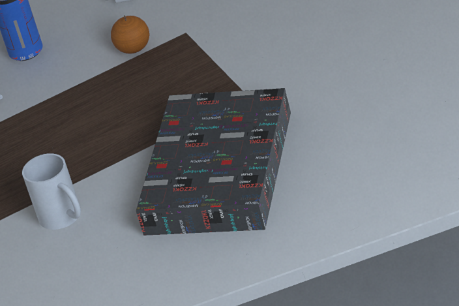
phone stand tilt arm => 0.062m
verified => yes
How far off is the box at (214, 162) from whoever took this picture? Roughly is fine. The box at (214, 162) sits about 3.4m away.
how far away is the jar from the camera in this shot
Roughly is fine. The depth is 3.7m.
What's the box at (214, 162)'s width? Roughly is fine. That'd be about 0.2m.
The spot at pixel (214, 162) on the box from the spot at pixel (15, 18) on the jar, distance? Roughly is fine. Roughly 0.6m in a straight line.
